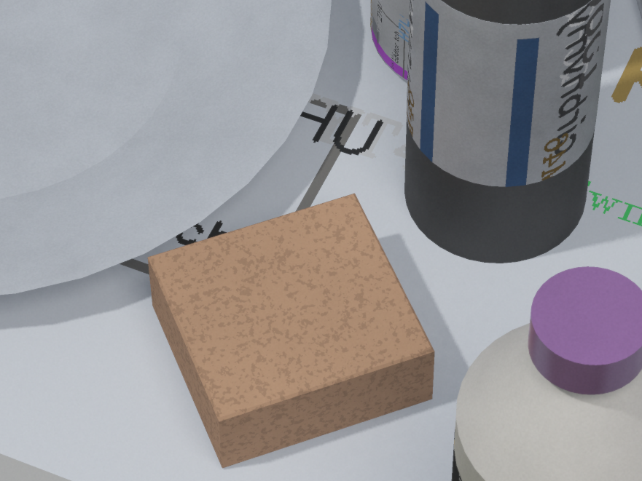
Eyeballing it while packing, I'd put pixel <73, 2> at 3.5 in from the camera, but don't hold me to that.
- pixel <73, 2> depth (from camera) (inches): 35.3
